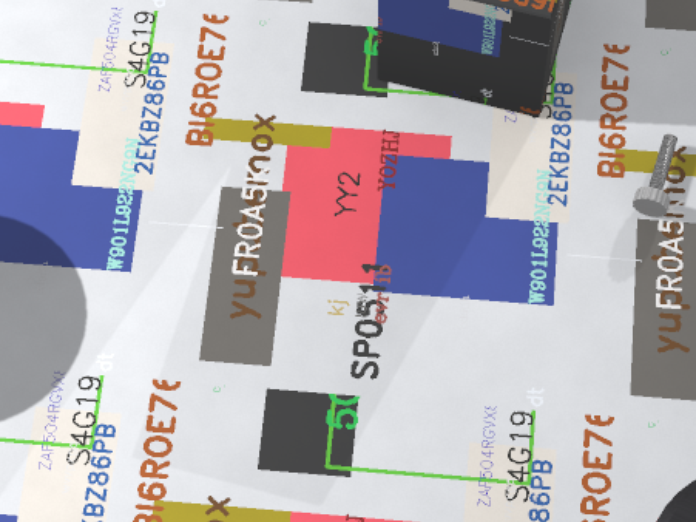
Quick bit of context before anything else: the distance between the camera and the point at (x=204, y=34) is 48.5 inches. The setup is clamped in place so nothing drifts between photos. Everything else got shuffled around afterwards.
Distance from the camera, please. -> 48.5 inches
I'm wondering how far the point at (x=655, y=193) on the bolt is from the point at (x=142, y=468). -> 10.9 inches
